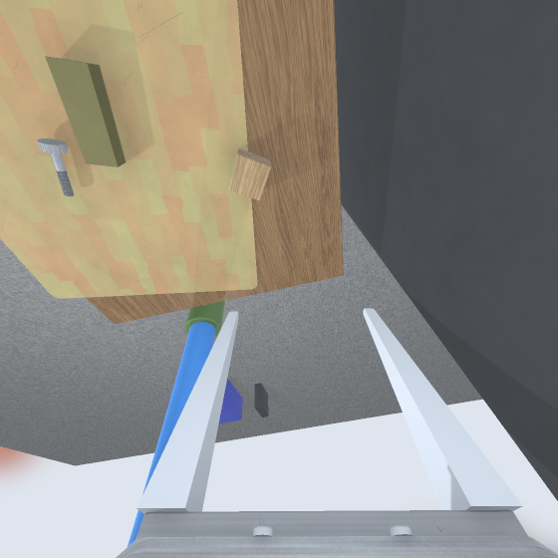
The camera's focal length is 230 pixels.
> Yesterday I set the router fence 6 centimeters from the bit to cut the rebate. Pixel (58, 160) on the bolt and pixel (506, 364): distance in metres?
0.625m
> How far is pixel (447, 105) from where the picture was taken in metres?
0.261m
